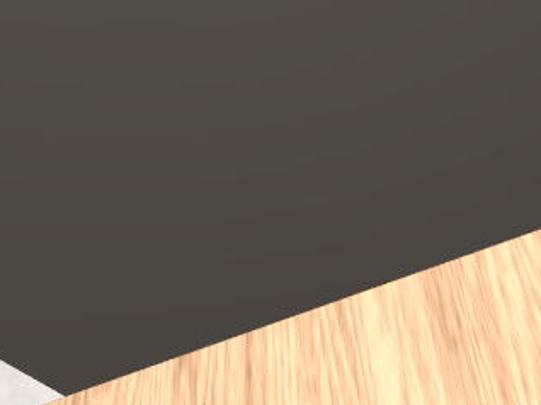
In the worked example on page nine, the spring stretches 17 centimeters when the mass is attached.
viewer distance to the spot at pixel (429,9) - 35.6 centimeters
